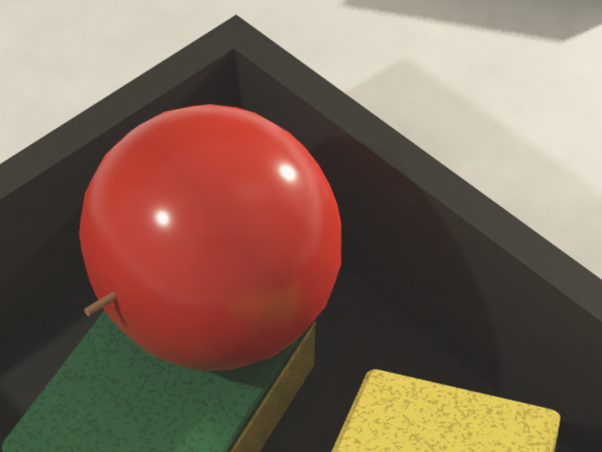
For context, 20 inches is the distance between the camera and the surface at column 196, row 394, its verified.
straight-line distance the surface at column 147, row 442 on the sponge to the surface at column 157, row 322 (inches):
2
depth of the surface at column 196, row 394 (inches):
20
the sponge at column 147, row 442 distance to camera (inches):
19
